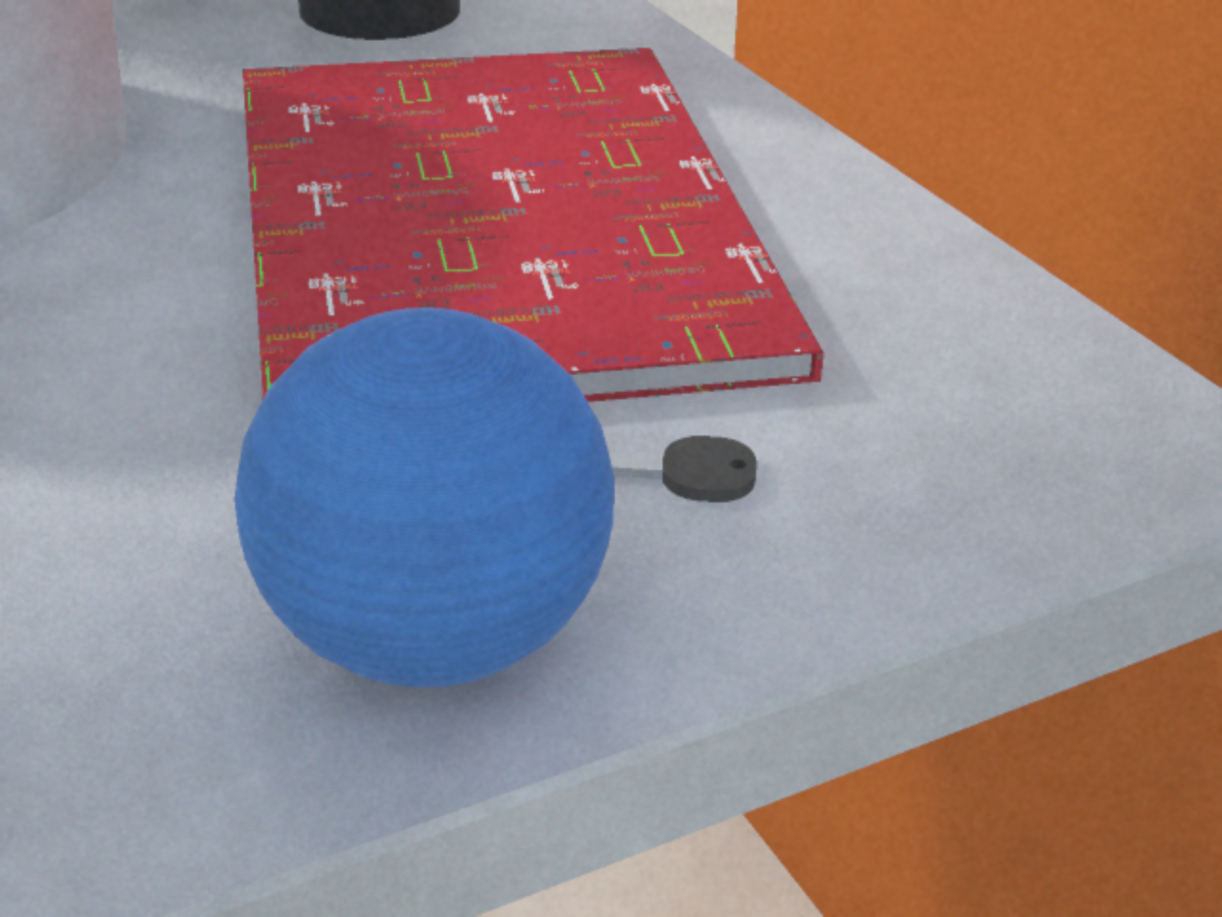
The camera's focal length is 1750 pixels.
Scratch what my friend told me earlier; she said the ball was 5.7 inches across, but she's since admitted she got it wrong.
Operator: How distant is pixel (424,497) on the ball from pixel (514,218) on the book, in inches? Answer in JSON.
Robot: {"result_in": 8.1}
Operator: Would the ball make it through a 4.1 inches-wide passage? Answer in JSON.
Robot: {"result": true}
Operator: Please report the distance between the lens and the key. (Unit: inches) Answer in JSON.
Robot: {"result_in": 16}
